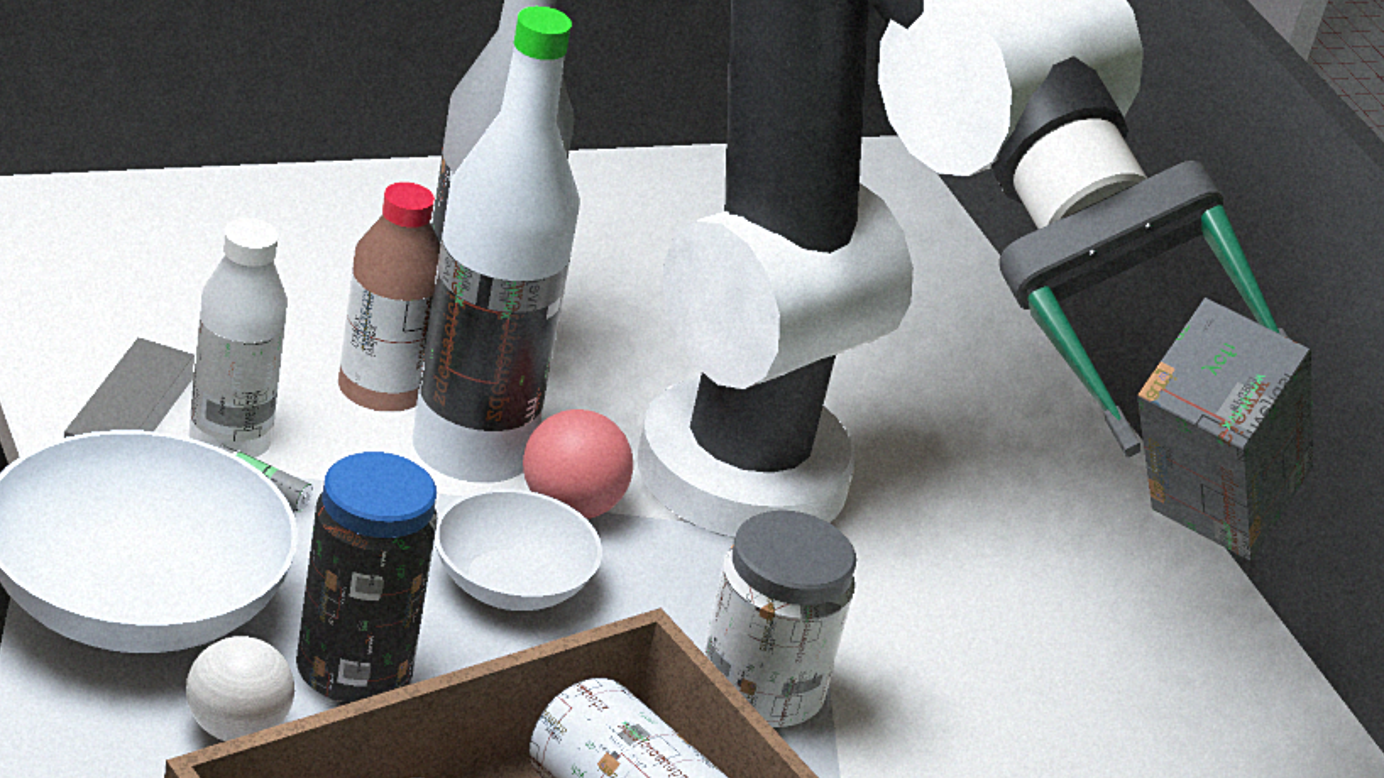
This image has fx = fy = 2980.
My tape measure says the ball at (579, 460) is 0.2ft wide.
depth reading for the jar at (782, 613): 5.2ft.
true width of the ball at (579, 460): 0.2ft.
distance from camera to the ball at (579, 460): 5.6ft.
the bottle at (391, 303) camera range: 5.7ft.
